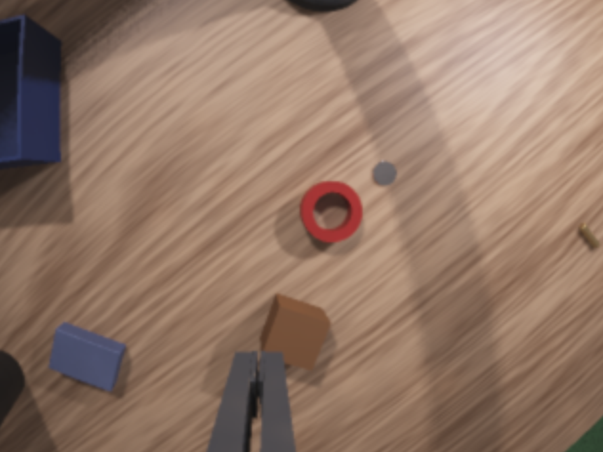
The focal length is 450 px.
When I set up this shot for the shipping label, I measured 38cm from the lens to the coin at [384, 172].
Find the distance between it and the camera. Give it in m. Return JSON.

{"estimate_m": 0.38}

